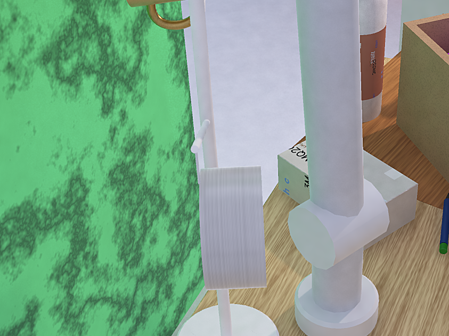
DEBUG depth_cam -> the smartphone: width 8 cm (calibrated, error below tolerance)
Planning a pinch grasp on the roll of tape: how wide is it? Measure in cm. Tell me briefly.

4.8 cm, roughly.

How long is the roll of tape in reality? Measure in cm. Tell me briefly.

I'd put the roll of tape at 9.5 cm.

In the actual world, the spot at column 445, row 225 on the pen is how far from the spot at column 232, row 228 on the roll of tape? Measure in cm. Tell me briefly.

It comes to 52.2 cm.

